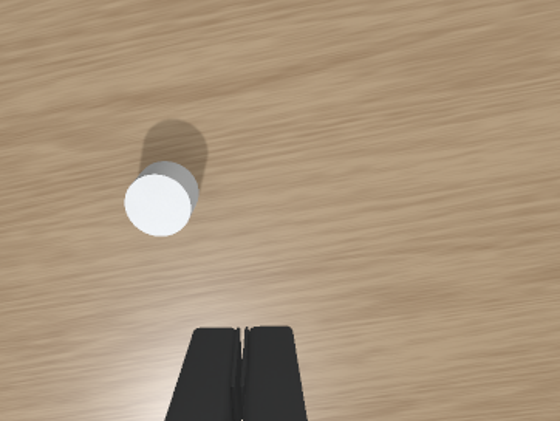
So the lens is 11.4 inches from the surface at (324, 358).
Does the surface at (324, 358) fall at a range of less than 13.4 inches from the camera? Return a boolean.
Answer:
true
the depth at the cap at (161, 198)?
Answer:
9.6 inches
